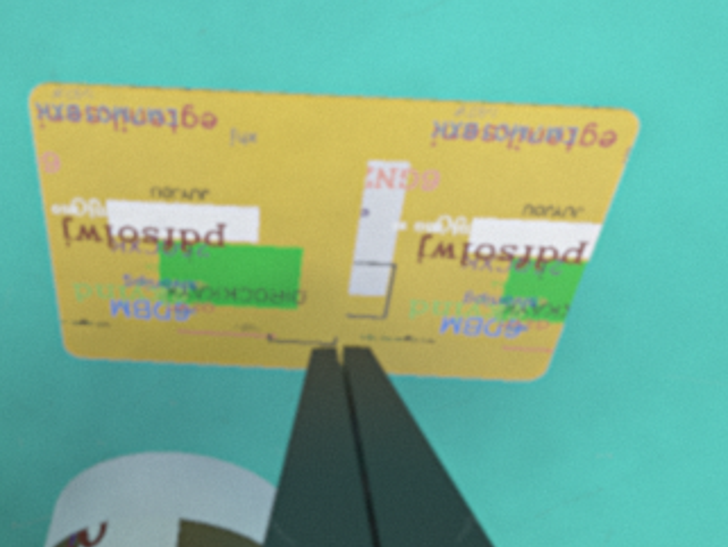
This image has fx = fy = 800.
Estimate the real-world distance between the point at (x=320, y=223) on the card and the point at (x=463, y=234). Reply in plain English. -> The point at (x=320, y=223) on the card and the point at (x=463, y=234) are 22 mm apart.
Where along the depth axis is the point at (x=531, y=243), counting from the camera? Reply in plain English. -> Seen from the camera, the point at (x=531, y=243) lies at a depth of 131 mm.
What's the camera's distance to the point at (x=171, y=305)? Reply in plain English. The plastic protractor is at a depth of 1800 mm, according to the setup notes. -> The camera sees the point at (x=171, y=305) at a depth of 133 mm.
